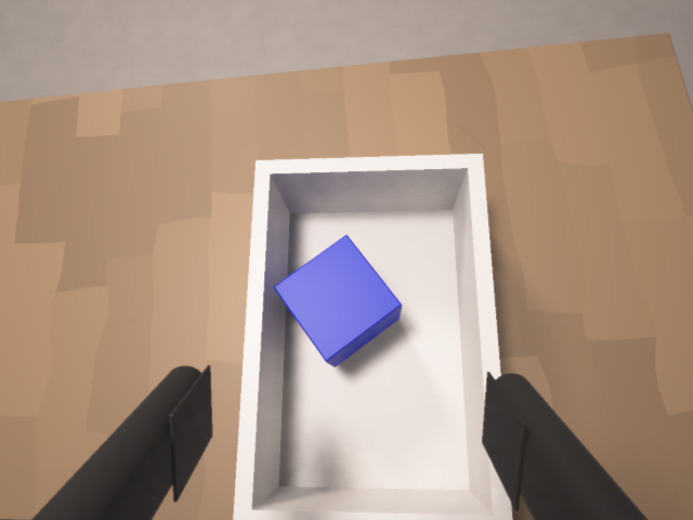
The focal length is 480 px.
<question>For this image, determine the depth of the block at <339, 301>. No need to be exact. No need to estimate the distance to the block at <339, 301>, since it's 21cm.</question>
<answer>21cm</answer>
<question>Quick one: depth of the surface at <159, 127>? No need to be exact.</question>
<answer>29cm</answer>
